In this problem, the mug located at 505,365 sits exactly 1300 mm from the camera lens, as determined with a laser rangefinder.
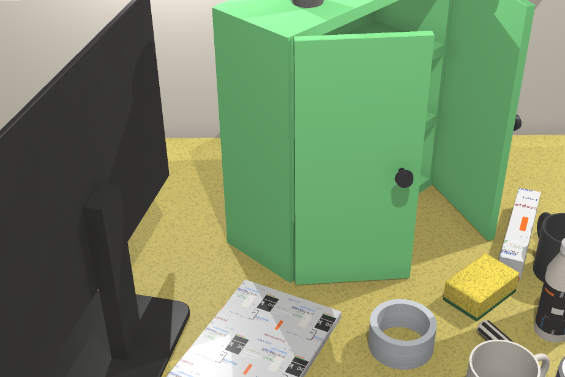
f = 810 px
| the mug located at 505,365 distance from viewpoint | 1300 mm |
